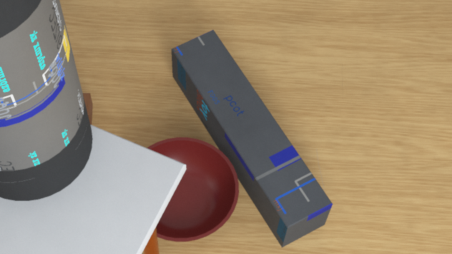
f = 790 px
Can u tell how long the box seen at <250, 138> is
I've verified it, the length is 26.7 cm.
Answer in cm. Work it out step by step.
Real span = 26.7 cm (your figure)
There's nothing to calculate: the length is 26.7 cm.
